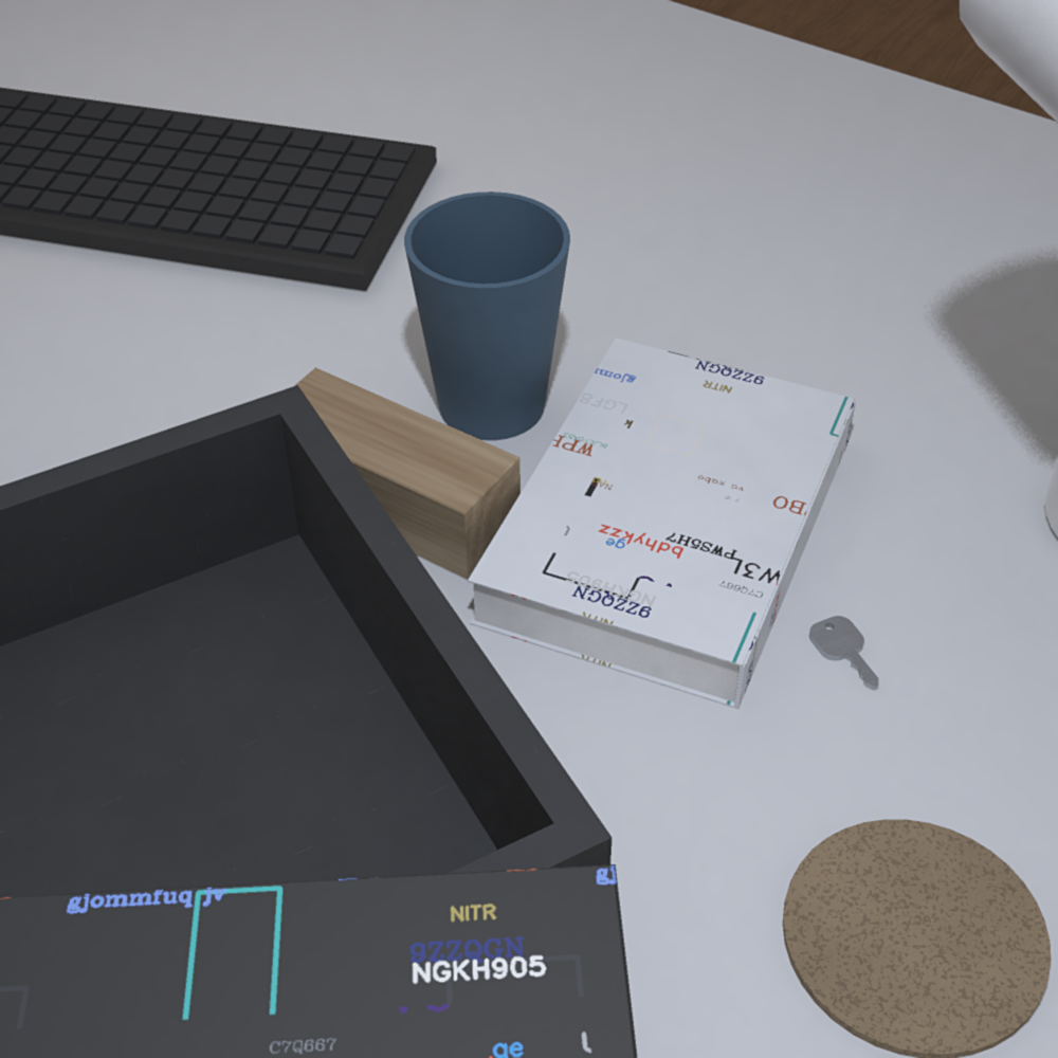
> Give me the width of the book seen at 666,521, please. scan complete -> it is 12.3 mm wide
I think there's been a mix-up: it looks like 12.3 cm, not 12.3 mm.
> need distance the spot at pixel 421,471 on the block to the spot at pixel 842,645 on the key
Approximately 19.4 cm.
